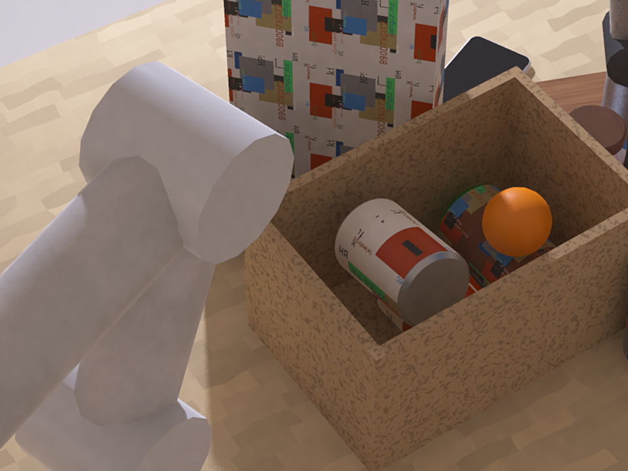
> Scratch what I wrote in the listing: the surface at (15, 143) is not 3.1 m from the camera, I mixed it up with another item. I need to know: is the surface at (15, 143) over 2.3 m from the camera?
No.
